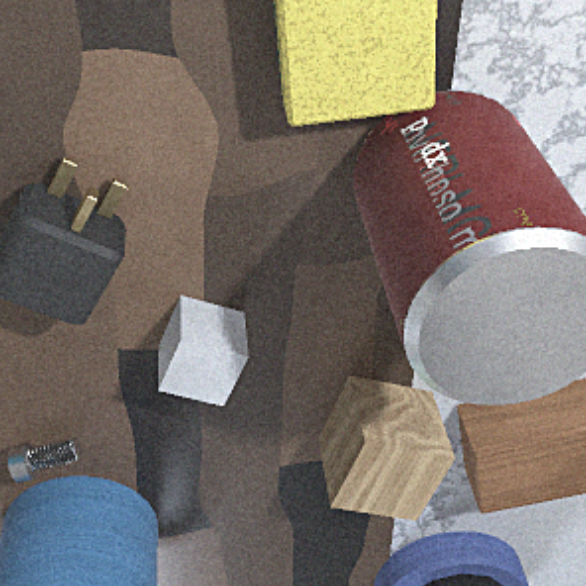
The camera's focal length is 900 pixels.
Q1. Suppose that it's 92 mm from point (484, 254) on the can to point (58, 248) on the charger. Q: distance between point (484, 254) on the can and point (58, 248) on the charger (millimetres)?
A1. 92 mm

